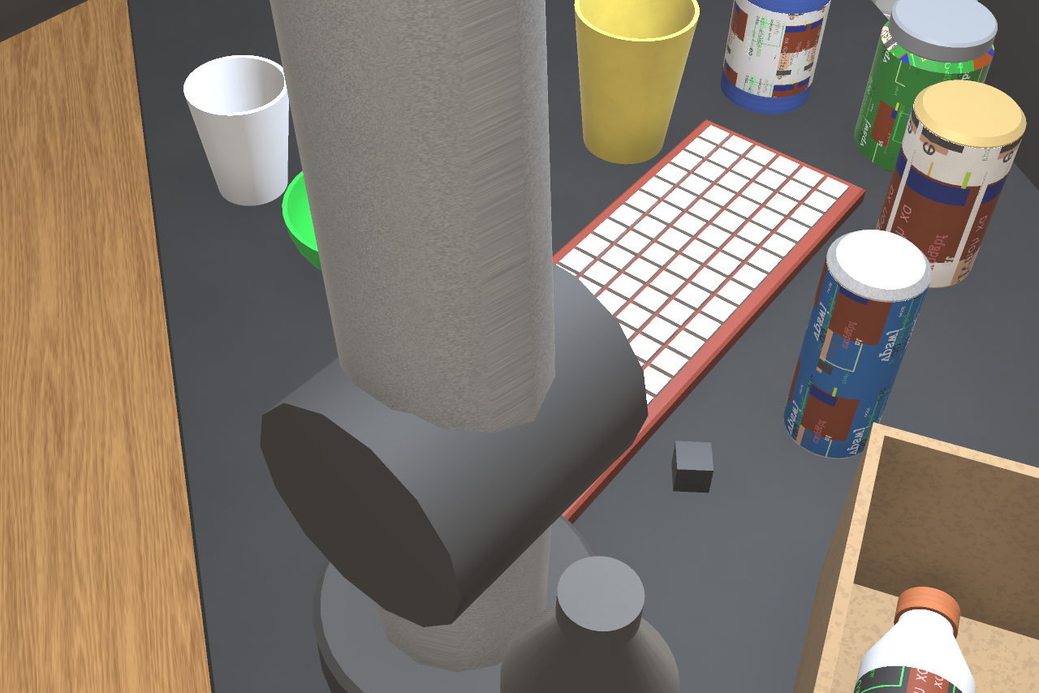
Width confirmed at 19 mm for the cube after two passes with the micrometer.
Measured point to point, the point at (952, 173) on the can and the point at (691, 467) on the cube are 204 mm apart.
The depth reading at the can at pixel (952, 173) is 626 mm.
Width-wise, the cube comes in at 19 mm.
